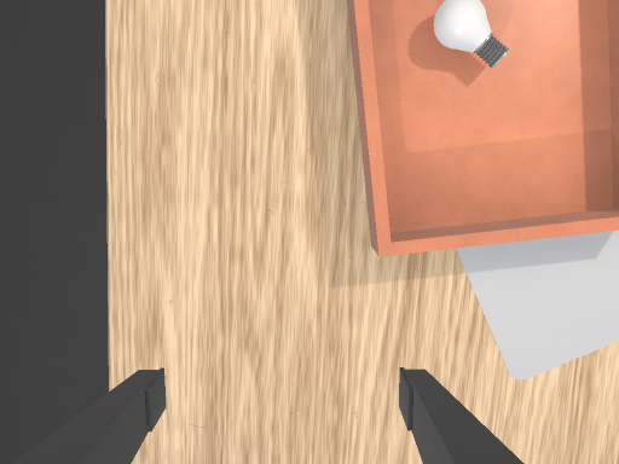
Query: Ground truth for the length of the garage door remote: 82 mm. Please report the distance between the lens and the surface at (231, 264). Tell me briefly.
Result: 298 mm from the camera.
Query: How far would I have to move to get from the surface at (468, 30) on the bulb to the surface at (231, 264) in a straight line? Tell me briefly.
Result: About 194 mm apart.
